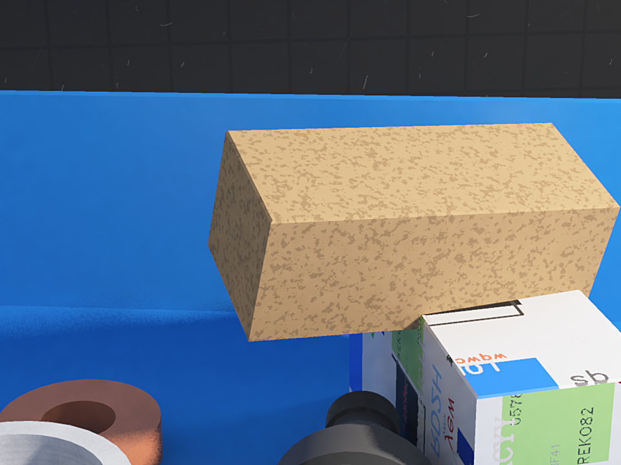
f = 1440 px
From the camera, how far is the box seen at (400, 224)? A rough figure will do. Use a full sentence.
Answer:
The scene depth at the box seen at (400, 224) is 51 cm.
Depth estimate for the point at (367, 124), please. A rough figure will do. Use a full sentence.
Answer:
The distance from the camera to the point at (367, 124) is 71 cm.
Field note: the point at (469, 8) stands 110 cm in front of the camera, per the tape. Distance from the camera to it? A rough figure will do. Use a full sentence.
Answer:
The point at (469, 8) is at a depth of 110 cm.
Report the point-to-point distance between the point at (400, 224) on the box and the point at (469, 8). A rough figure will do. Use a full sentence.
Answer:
Measured point to point, the point at (400, 224) on the box and the point at (469, 8) are 62 cm apart.
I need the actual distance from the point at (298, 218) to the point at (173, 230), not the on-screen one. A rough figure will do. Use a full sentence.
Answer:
Between the point at (298, 218) and the point at (173, 230), the distance is 24 cm.
